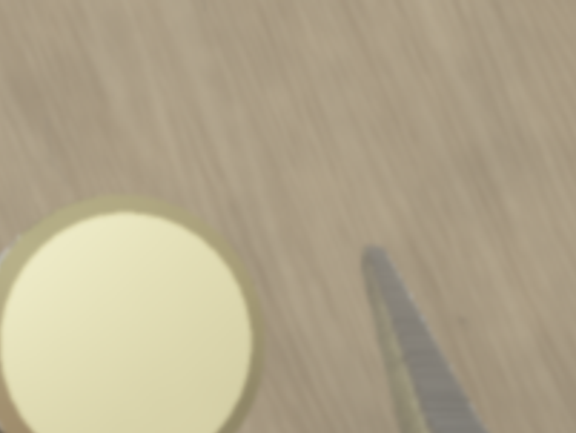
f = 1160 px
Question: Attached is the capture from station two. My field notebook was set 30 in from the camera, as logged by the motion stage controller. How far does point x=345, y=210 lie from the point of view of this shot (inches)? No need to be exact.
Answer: ~14 in

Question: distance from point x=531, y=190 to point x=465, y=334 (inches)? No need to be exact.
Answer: ~2 in

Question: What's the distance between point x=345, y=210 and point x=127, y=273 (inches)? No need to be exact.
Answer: ~6 in

